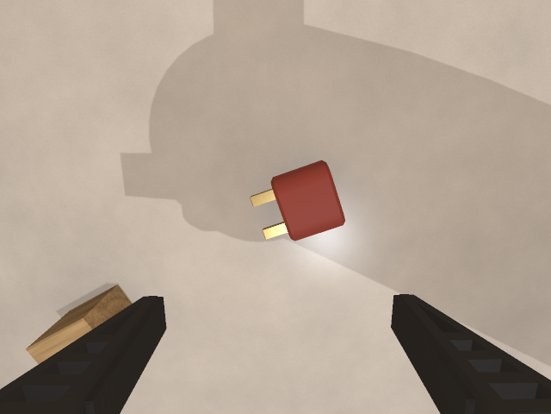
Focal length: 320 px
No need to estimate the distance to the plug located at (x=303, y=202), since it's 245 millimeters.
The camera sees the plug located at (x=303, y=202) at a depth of 245 millimeters.
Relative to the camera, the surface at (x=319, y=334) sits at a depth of 306 millimeters.
